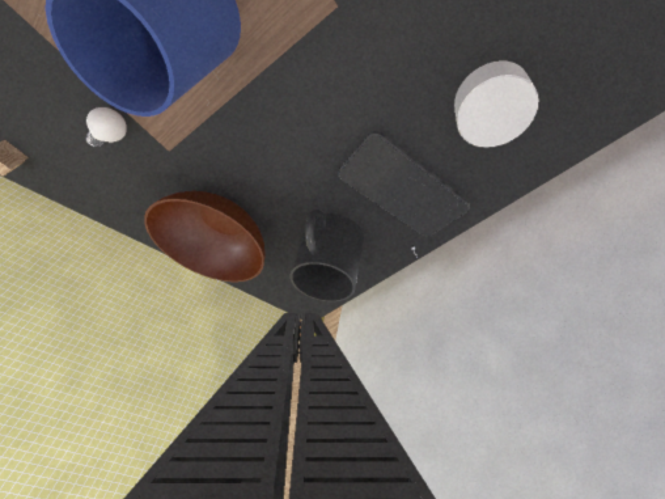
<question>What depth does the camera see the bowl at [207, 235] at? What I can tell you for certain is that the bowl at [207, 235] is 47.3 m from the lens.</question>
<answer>47.3 m can't be right. It looks like about 47.3 cm.</answer>
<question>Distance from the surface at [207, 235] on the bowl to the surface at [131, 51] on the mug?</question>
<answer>approx. 27.4 cm</answer>
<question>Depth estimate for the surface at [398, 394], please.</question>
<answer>approx. 44.1 cm</answer>
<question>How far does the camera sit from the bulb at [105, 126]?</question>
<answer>approx. 32.5 cm</answer>
